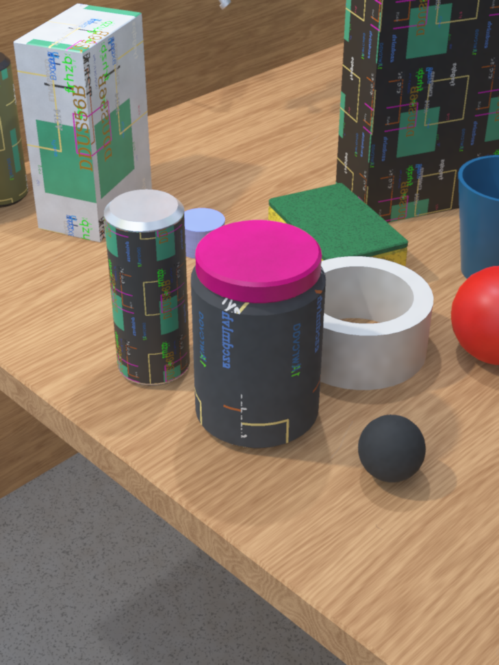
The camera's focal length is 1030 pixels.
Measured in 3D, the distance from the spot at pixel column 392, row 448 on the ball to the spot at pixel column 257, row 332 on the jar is 10.9 centimetres.
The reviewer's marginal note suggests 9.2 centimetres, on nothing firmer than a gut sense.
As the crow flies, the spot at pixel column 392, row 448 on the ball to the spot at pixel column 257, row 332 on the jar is 10.9 centimetres.
